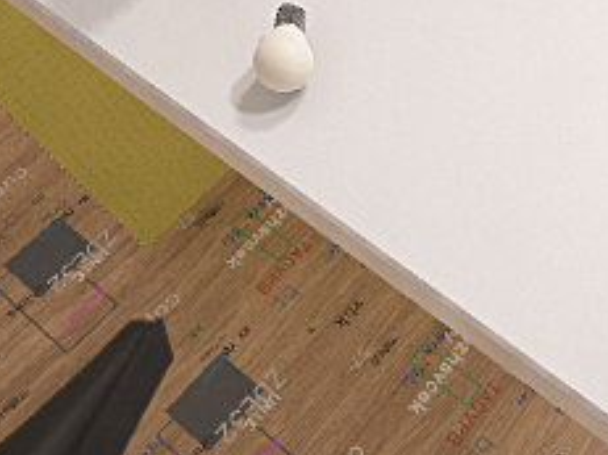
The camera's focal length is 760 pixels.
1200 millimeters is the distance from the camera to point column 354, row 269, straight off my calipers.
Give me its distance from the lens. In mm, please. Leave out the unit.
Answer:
1200
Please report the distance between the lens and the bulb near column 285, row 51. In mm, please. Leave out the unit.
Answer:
313
